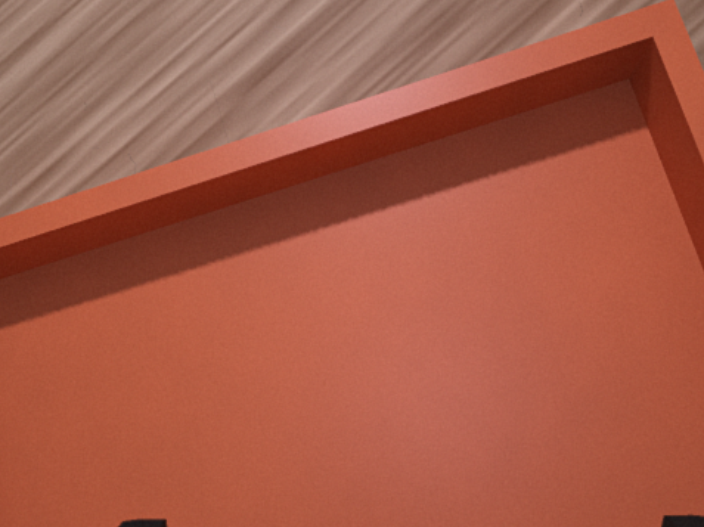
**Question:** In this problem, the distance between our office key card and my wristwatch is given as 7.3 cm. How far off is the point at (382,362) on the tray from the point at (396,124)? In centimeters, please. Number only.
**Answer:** 6.2

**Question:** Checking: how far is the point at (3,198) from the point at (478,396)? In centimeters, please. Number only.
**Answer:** 15.4

